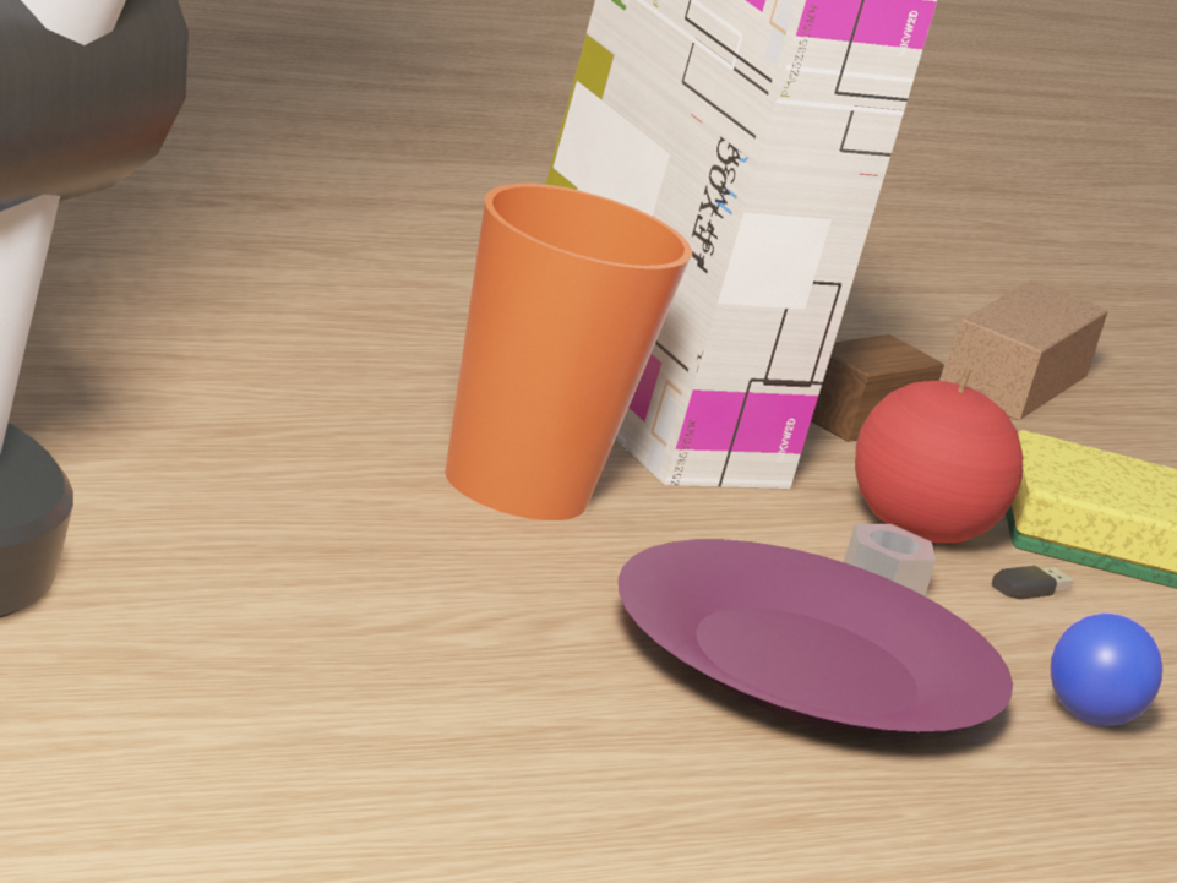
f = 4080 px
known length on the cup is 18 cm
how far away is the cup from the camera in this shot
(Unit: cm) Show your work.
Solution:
Actual span = 18.0 cm (as stated)
Edge pixels: (543, 519), (593, 193)
Span in the image = sqrt((593 - 543)^2 + (519 - 193)^2) = 330 px
Depth = focal length * actual span / span in the image = 4080 * 18.0 / 330 = 222.5 cm
